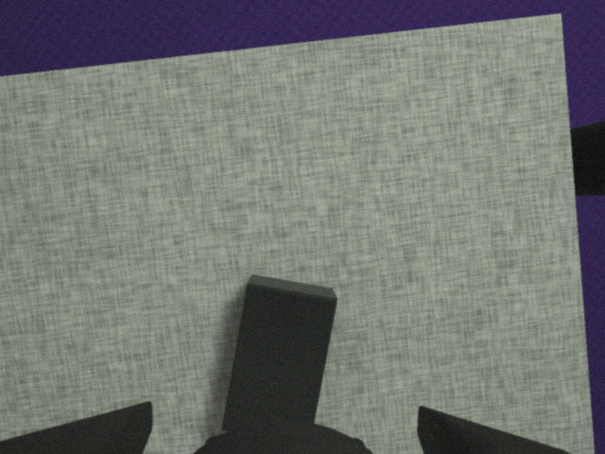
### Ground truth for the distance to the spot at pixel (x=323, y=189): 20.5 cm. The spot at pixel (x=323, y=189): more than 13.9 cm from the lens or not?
Yes.

